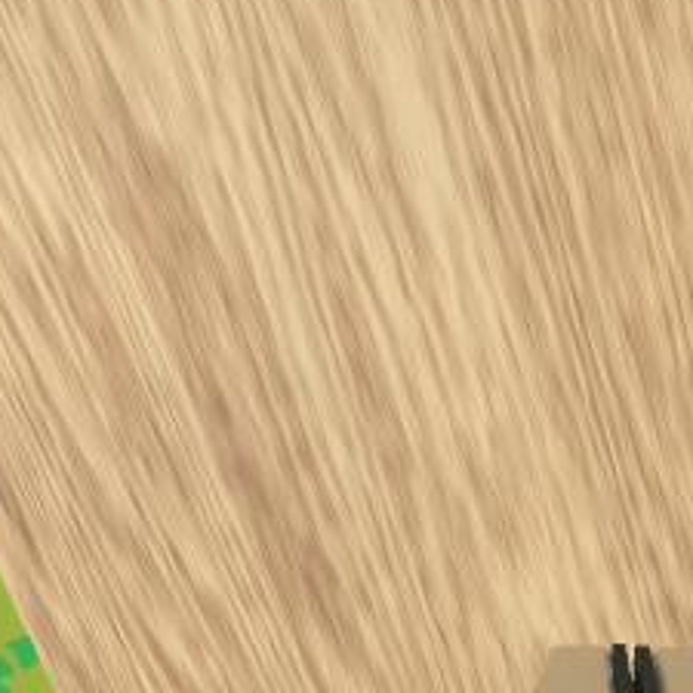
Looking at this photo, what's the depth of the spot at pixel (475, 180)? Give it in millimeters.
215
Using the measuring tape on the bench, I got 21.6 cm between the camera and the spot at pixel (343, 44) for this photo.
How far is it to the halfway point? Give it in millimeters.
108
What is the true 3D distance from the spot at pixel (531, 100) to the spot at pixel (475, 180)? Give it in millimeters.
19
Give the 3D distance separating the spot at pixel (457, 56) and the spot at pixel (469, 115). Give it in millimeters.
11
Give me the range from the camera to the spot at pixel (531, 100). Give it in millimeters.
210
